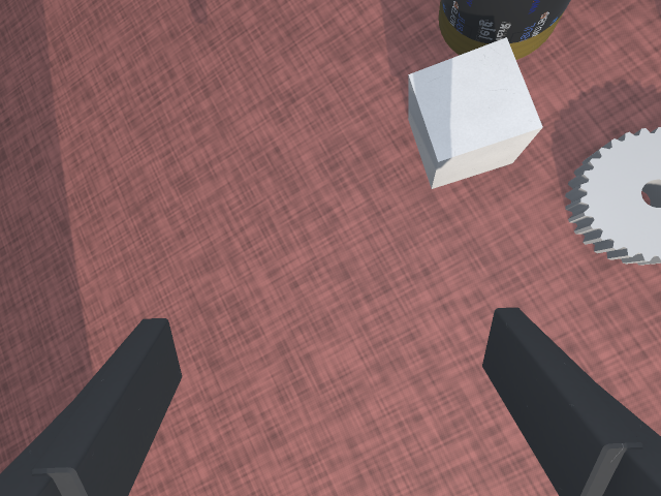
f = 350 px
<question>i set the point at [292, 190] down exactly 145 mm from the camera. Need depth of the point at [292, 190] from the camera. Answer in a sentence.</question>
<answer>The camera is 145 mm from the point at [292, 190].</answer>
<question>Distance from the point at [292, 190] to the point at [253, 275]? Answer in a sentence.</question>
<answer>It comes to 38 mm.</answer>
